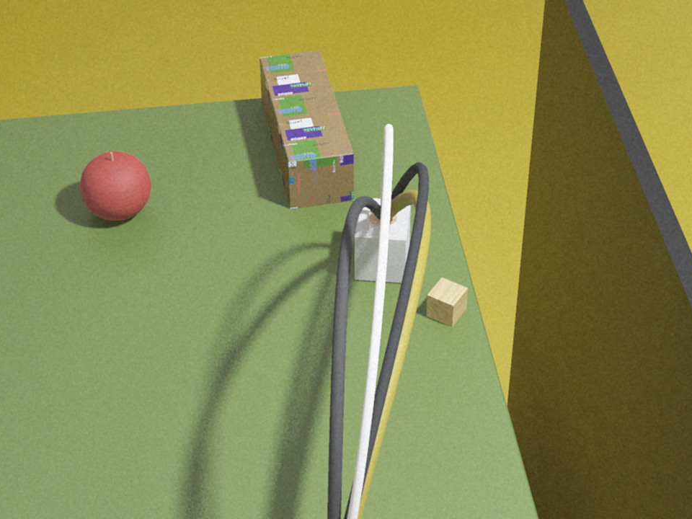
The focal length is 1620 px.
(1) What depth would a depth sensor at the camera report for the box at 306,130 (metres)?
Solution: 1.71 meters
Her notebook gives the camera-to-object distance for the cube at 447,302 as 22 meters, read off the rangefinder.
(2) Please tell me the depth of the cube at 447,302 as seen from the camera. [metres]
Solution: That 22 meters doesn't fit this picture. I'd estimate 1.57 meters.
